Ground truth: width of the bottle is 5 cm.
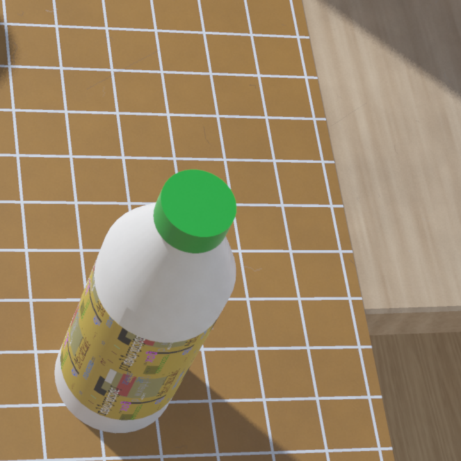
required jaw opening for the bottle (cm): 5
